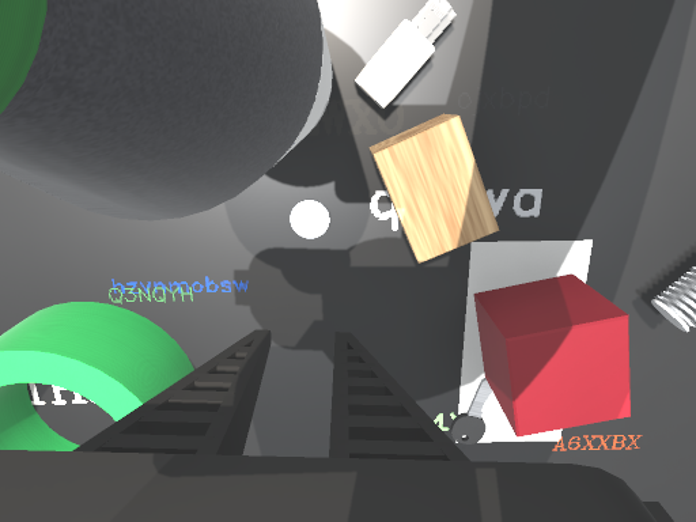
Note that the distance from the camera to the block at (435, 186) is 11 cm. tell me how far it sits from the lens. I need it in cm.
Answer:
Measured from the camera, the block at (435, 186) is 11 cm away.
